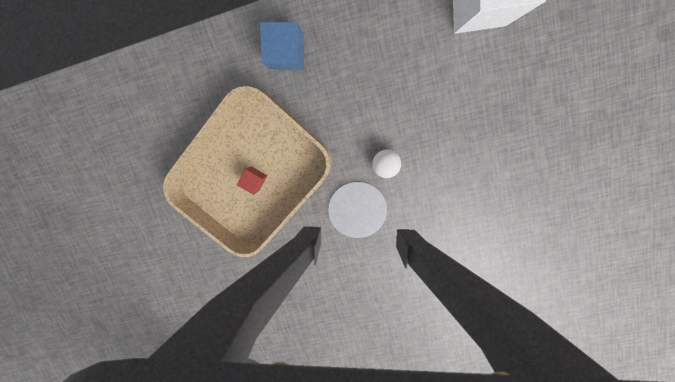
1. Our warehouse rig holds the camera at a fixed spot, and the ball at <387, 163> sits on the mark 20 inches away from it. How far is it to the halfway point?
That would be 10 inches.
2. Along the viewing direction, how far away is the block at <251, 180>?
That's 21.2 inches.
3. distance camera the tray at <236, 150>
22.2 inches from the camera.
